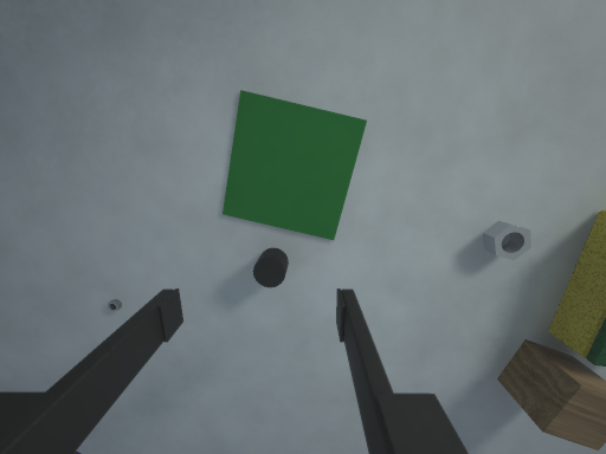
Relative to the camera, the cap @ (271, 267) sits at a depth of 188 millimetres.
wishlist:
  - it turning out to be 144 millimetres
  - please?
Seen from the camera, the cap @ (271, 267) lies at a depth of 188 millimetres.
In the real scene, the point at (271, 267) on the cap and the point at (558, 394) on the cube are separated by 238 millimetres, point to point.
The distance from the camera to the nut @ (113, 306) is 227 millimetres.
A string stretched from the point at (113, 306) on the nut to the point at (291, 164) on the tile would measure 214 millimetres.
